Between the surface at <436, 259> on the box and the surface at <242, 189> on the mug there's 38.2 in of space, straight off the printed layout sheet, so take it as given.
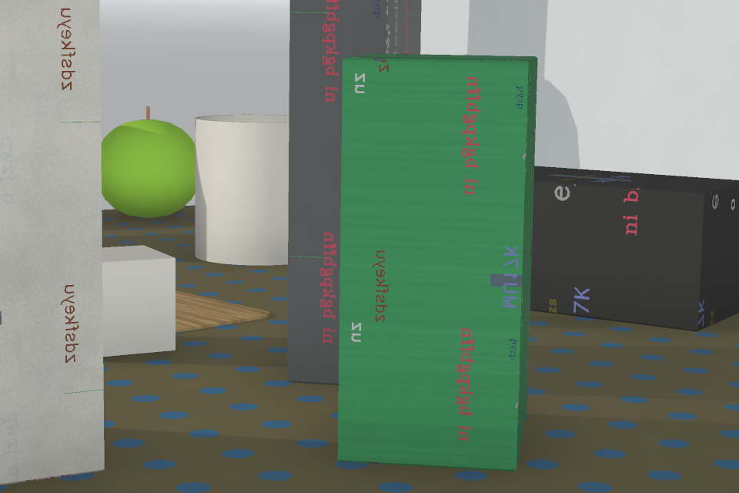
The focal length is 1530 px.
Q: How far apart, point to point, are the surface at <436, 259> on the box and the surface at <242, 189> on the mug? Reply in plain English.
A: Using the given value, 38.2 in.
